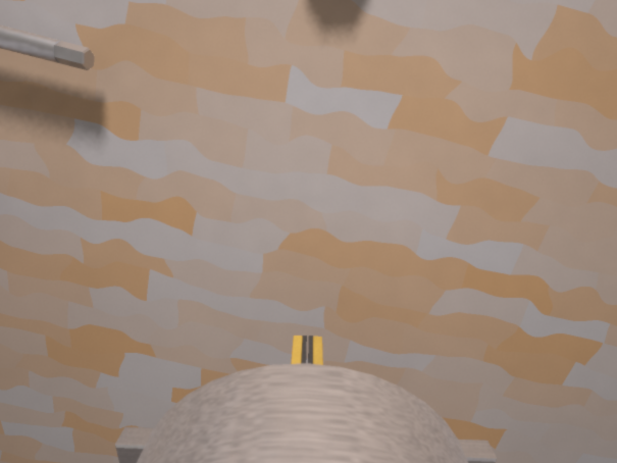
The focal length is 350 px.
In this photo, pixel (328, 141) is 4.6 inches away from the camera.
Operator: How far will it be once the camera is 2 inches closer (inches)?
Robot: 2.6 inches
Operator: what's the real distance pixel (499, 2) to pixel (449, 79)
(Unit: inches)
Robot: 0.9 inches
